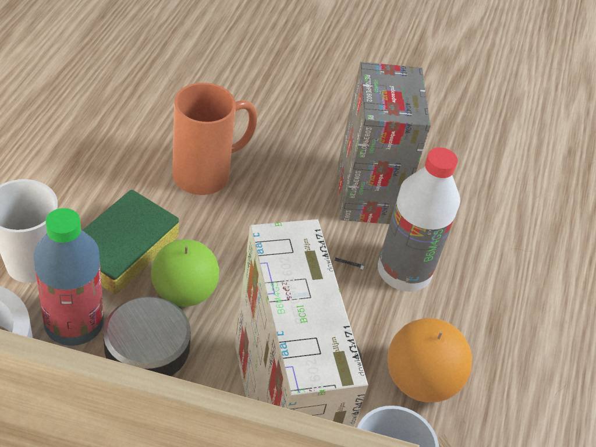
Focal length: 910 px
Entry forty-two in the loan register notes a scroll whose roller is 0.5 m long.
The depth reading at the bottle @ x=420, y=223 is 0.923 m.
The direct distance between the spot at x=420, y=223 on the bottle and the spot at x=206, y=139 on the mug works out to 0.254 m.
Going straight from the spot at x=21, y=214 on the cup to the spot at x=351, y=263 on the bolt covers 0.359 m.
